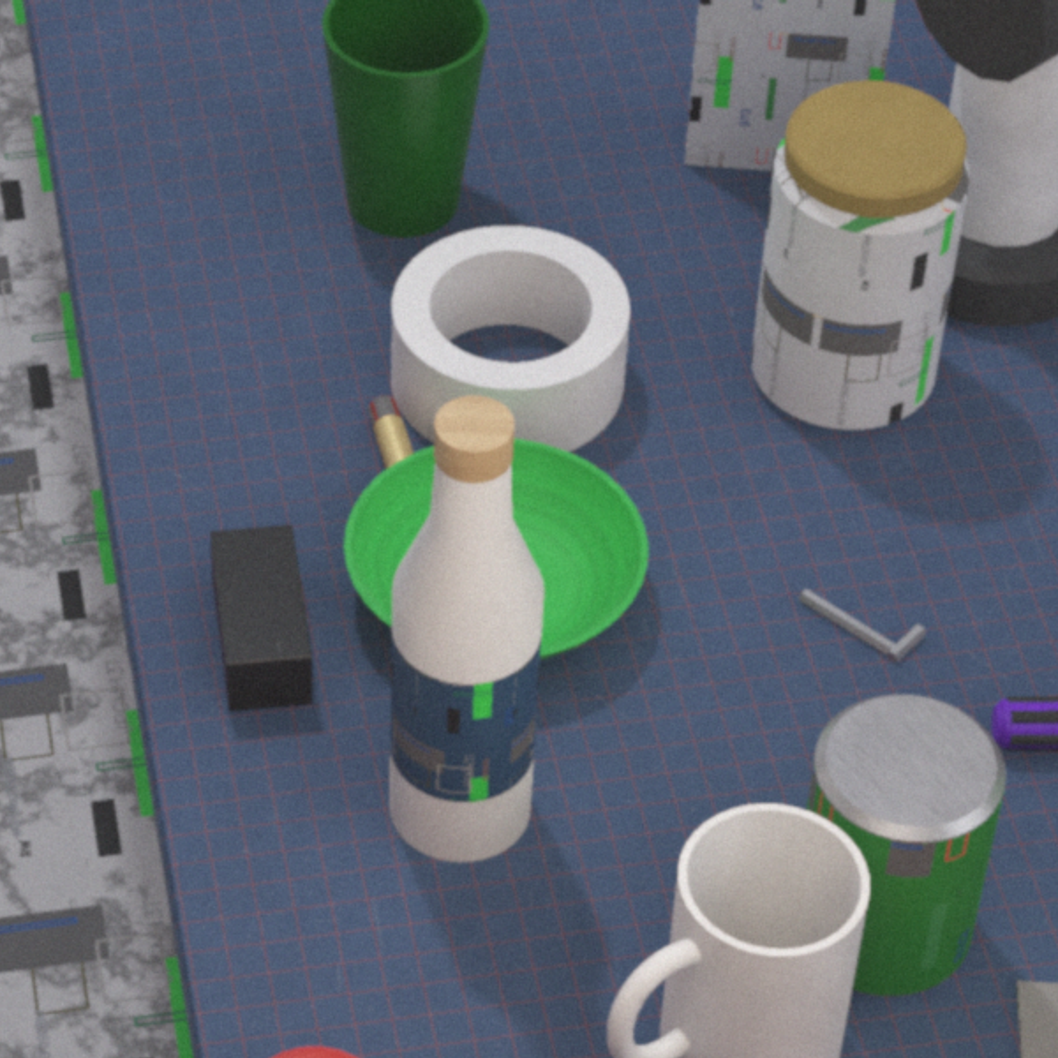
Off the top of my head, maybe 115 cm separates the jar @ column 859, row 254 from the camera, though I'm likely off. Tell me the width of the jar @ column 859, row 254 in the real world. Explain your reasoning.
Distance from the camera ≈ 158.3 cm
Edges: (765, 239), (953, 270)
Apparent size = sqrt((953 - 765)^2 + (270 - 239)^2) = 191 px
Focal length ≈ 3510 px
Actual size = distance from the camera * apparent size / focal length = 158.3 * 191 / 3510 = 8.6 cm
